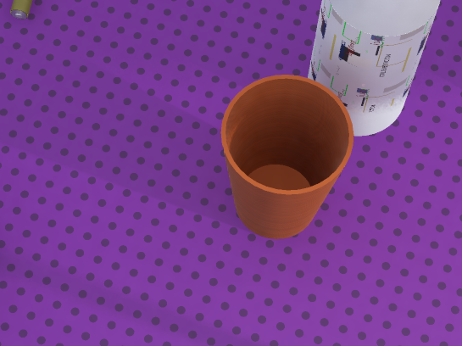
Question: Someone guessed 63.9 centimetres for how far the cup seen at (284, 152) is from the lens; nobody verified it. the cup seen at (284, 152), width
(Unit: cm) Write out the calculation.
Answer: Distance from the camera ≈ 83.4 cm
Edges: (223, 119), (332, 185)
Apparent size = √((332 − 223)² + (185 − 119)²) = 127 px
Focal length ≈ 1270 px
True size = distance from the camera × apparent size / focal length = 83.4 × 127 / 1270 = 8.3 cm
